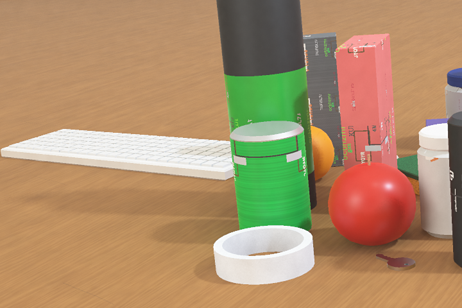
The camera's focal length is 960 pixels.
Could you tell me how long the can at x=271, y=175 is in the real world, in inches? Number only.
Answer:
4.2
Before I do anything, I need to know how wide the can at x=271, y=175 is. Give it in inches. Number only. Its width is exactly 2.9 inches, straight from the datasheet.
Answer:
2.9
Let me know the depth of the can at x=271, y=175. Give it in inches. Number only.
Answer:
37.4
